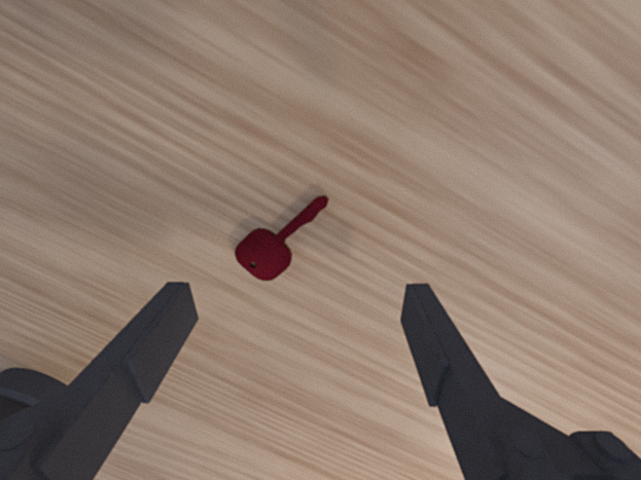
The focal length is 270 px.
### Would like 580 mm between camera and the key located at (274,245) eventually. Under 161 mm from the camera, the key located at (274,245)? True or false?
True.

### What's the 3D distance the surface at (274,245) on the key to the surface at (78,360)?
199 mm.

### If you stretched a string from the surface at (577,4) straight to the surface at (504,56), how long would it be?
23 mm.

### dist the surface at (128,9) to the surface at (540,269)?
207 mm.

